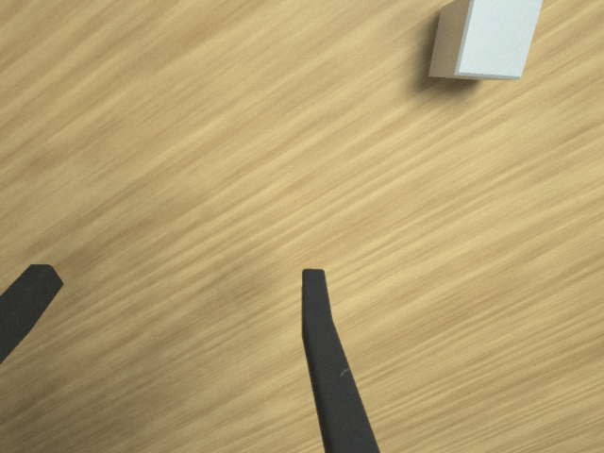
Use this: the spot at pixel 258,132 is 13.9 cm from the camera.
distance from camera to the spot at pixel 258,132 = 13.9 cm.
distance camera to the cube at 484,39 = 10.9 cm.
